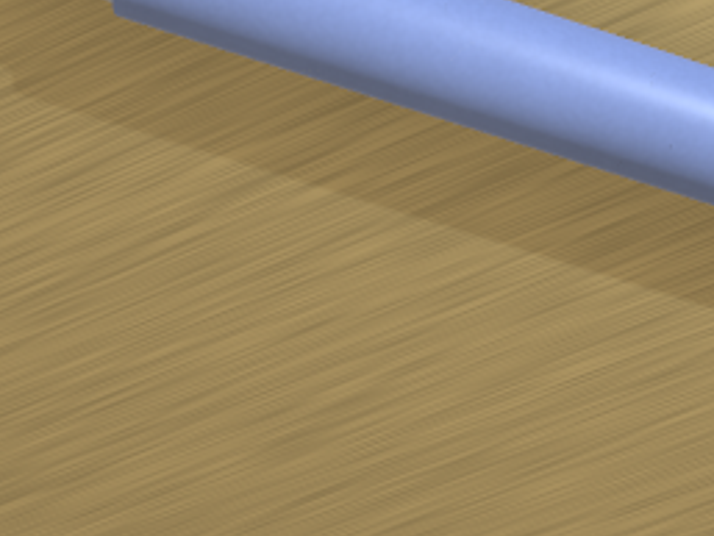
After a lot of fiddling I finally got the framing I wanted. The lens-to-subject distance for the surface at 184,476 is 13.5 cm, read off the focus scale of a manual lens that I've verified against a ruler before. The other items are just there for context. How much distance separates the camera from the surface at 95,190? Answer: 12.6 cm
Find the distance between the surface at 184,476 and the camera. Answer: 13.5 cm
